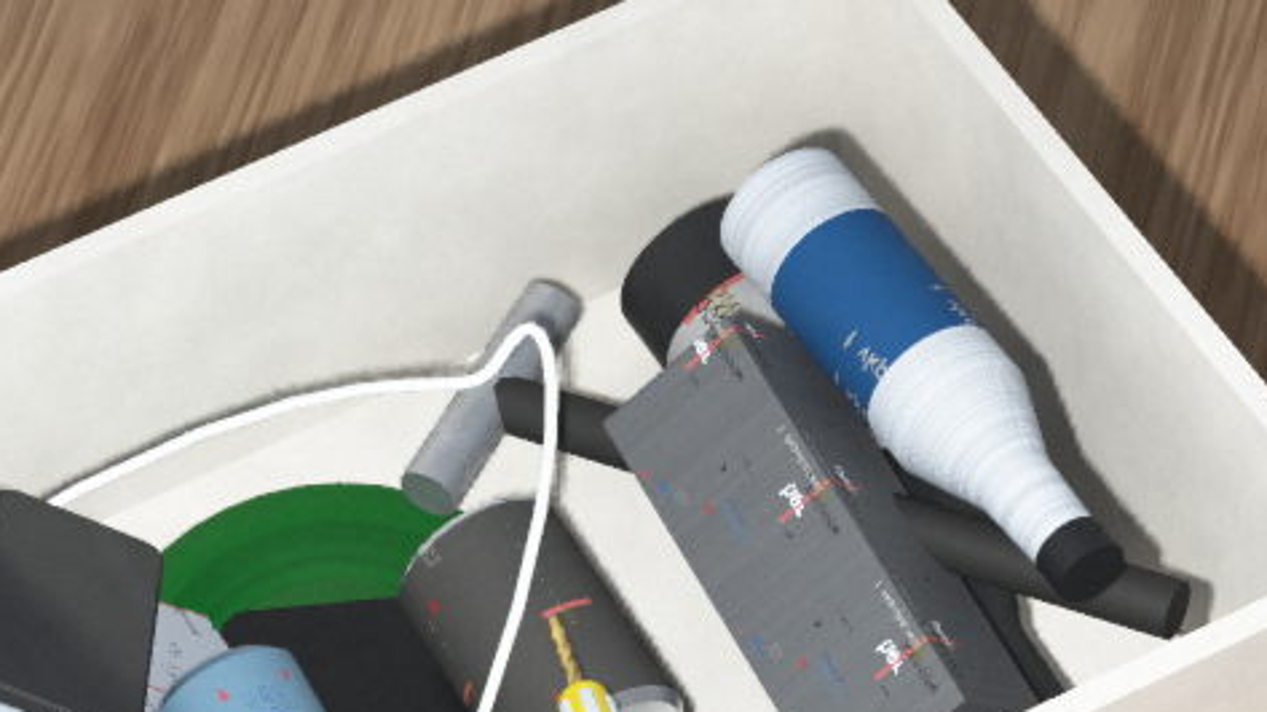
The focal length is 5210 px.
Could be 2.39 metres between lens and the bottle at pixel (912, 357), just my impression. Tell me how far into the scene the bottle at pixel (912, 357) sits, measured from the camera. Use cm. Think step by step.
Real size ≈ 5.9 cm
Edge pixels: (871, 429), (986, 333)
Size in pixels = sqrt((986 - 871)^2 + (429 - 333)^2) = 150 px
Depth = focal length * real size / size in pixels = 5210 * 5.9 / 150 = 204.9 cm
